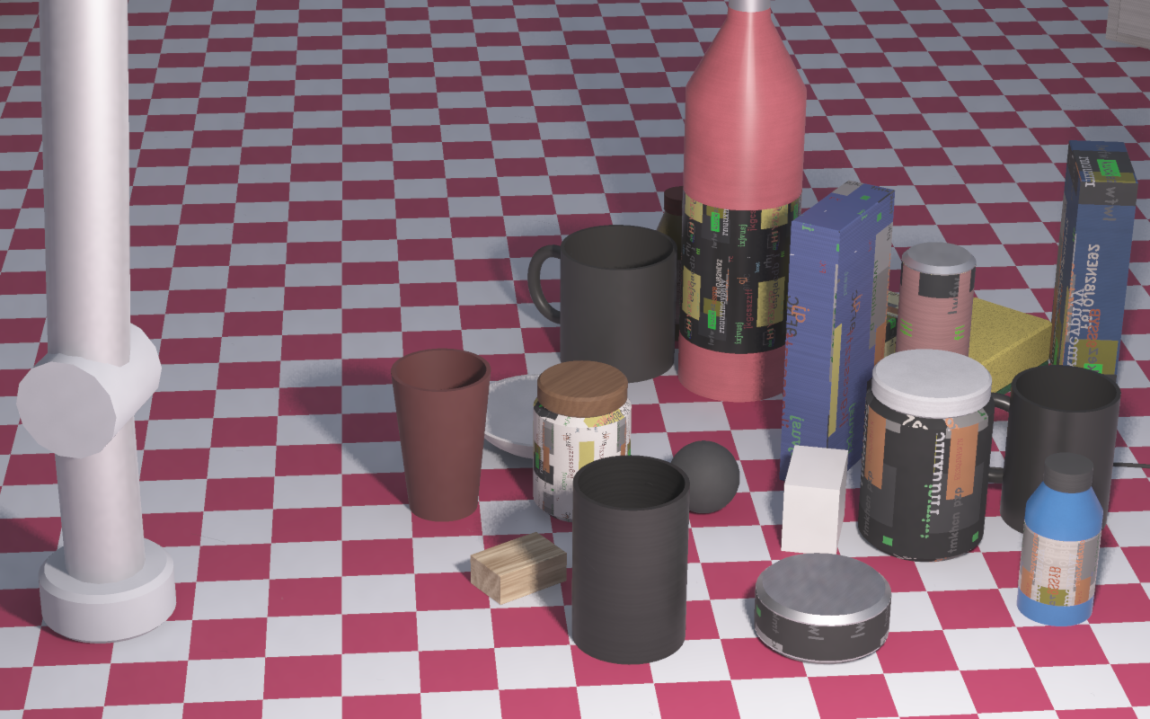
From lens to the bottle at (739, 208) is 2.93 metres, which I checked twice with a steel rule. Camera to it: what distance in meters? It's 2.93 metres away.
